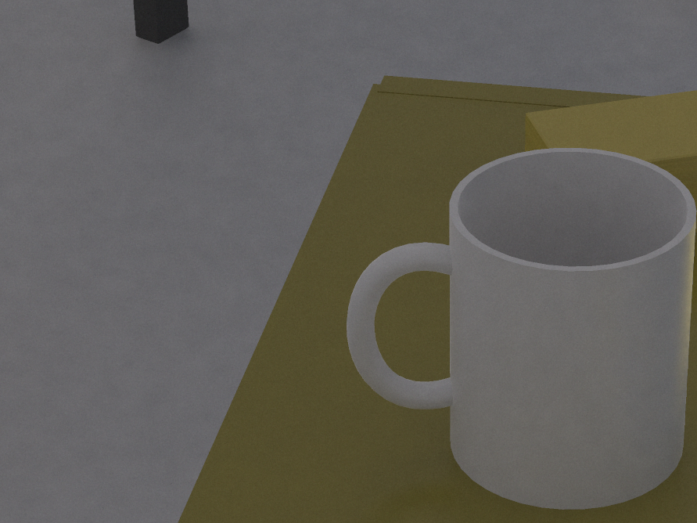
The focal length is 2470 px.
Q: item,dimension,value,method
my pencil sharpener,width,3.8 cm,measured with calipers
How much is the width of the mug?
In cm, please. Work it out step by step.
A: Depth ≈ 86.5 cm
Opposite edges: (347, 316), (689, 335)
Span in the image = sqrt((689 - 347)^2 + (335 - 316)^2) = 343 px
Actual span = depth * span in the image / focal length = 86.5 * 343 / 2470 = 12.0 cm
